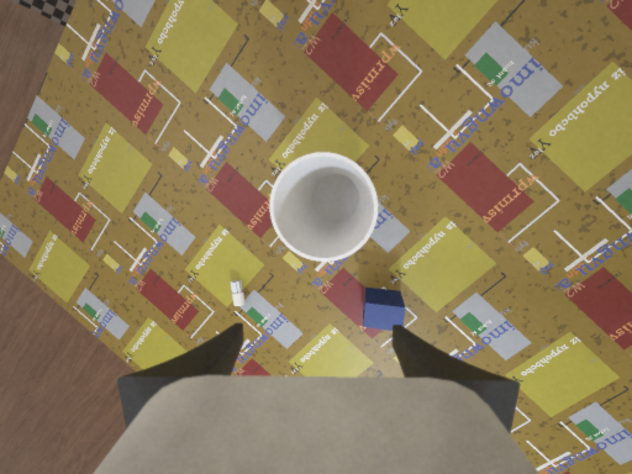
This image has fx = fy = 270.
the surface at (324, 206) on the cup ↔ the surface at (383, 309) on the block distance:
5.1 in
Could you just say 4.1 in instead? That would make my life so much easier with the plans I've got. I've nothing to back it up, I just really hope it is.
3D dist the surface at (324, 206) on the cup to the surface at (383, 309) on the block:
5.1 in
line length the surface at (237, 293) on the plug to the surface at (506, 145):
13.5 in
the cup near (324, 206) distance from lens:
12.2 in
